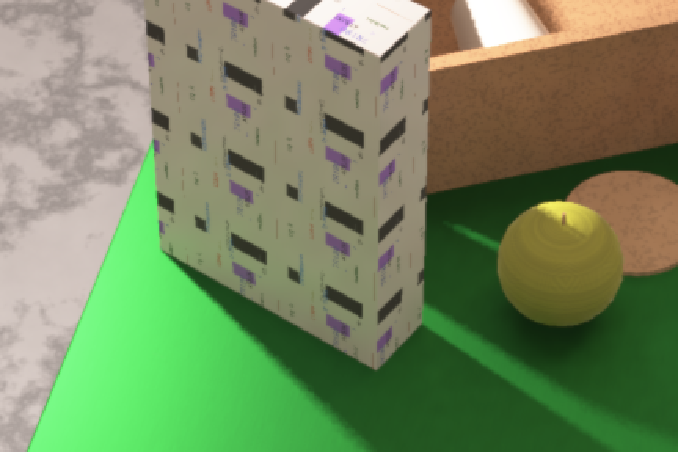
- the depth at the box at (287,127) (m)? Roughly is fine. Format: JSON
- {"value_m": 1.9}
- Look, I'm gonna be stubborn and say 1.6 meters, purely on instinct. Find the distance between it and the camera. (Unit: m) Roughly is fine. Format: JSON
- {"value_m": 1.9}
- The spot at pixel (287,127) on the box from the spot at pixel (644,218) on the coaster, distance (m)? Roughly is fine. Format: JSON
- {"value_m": 0.3}
